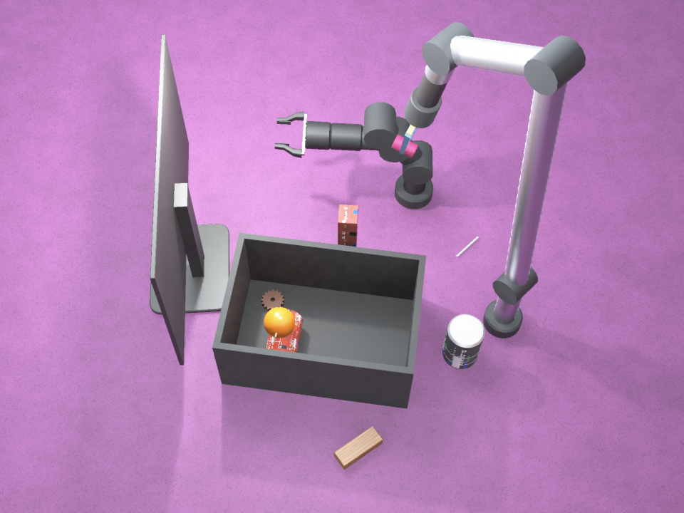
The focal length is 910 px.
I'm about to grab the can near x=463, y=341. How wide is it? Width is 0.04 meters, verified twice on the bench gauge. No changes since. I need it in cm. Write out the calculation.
Physical size = 4.0 cm, as given
There's nothing to calculate: the width is 4.0 cm.
